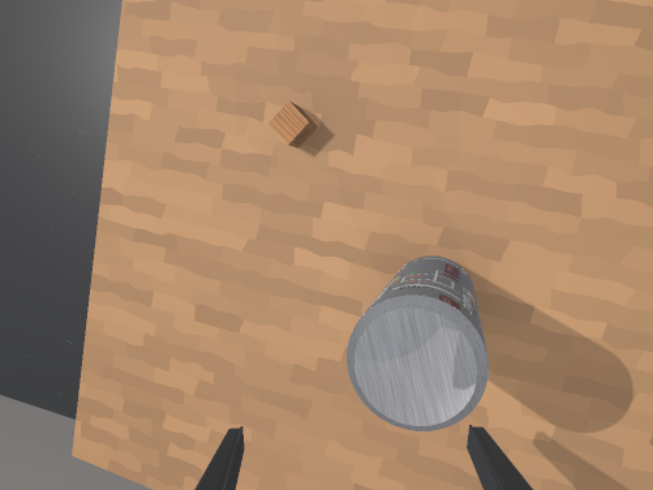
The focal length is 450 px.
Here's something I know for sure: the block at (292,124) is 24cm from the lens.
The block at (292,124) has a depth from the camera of 24cm.
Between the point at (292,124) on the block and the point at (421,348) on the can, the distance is 15cm.
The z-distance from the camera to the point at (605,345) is 22cm.
